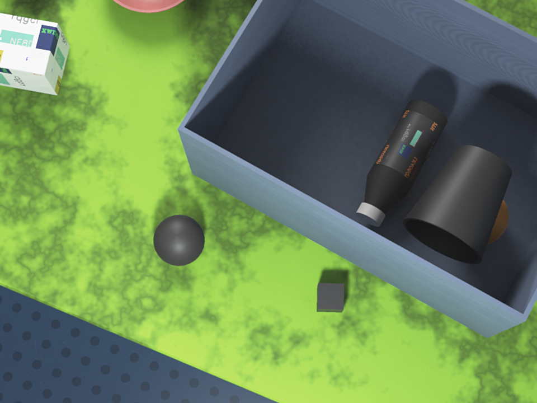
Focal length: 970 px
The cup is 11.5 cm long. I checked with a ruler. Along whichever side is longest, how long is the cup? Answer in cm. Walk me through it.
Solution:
Actual size ≈ 11.5 cm, as given
There's nothing to calculate: the length is 11.5 cm.
